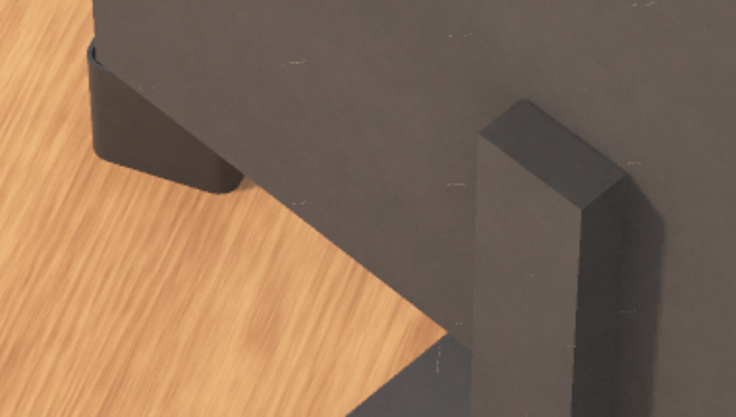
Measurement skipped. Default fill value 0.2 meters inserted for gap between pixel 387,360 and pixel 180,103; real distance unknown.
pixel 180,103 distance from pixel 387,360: 0.15 meters.
